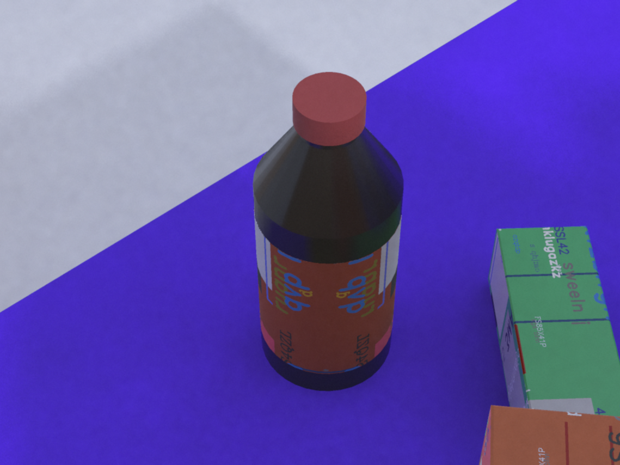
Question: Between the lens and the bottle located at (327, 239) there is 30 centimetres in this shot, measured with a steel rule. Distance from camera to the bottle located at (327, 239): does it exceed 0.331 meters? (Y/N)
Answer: N.

